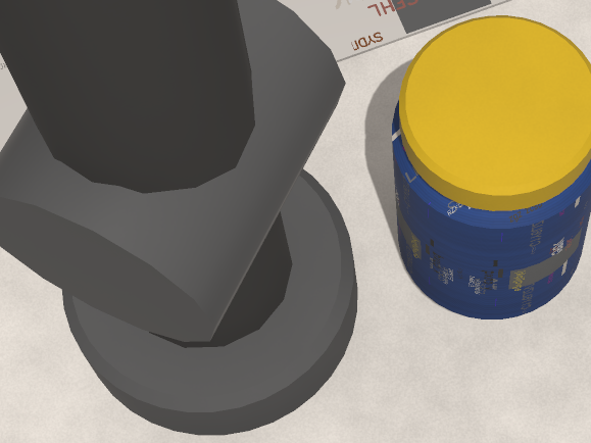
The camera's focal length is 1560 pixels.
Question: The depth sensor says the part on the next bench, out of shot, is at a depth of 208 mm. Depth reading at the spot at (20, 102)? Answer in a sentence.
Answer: I'd estimate 1396 mm.

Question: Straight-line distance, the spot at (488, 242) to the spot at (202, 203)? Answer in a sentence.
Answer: That's roughly 108 mm.

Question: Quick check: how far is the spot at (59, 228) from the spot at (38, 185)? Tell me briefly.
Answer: About 13 mm apart.

